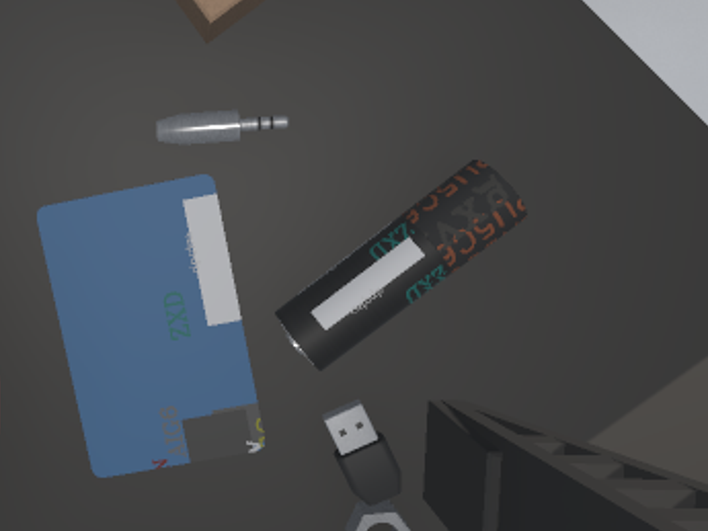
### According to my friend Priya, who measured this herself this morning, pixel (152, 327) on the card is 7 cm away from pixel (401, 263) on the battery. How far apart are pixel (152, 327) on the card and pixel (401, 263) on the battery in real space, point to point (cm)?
7

